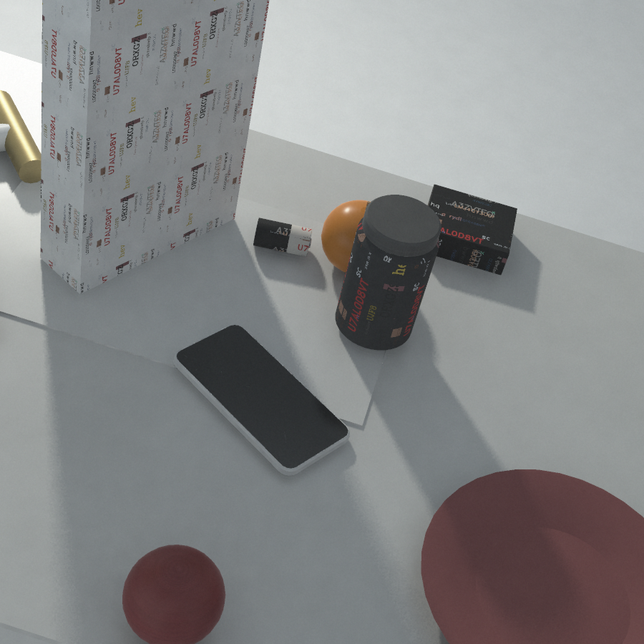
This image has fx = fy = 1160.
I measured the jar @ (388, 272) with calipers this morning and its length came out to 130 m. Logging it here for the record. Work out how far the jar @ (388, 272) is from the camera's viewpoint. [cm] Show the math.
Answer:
130 m can't be right, so I'll go by the picture.
Physical size ≈ 13.4 cm
Edges: (369, 348), (408, 197)
Size in the image = √((408 − 369)² + (348 − 197)²) = 156 px
Depth = focal length × physical size / size in the image = 1160 × 13.4 / 156 = 99.6 cm
